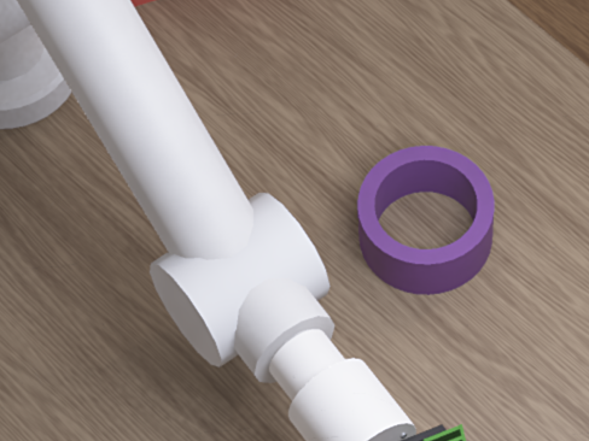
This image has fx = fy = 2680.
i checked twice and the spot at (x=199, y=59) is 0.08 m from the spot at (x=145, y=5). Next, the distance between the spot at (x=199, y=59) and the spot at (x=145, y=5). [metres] 0.08 m
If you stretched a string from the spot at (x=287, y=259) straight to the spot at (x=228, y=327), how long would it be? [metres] About 0.07 m
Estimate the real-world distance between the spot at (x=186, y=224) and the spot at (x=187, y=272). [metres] About 0.04 m
